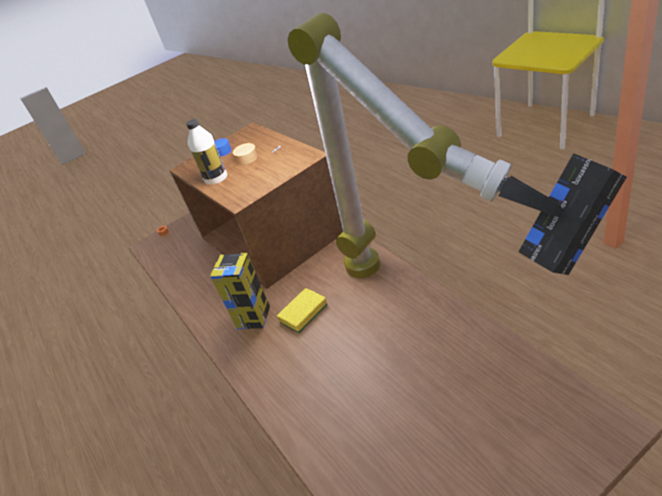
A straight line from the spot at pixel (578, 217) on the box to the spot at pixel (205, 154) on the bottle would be 89.1 cm long.
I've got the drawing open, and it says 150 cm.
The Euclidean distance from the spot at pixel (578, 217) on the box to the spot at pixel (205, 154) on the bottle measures 150 cm.
